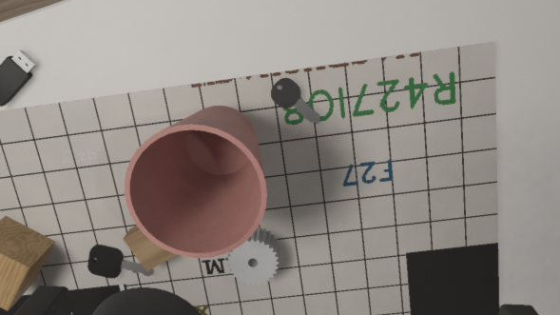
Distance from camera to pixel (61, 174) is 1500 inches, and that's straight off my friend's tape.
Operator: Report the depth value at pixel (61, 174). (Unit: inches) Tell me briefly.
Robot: It looks closer to 15.1 inches, so I'd double-check that 1500 inches.
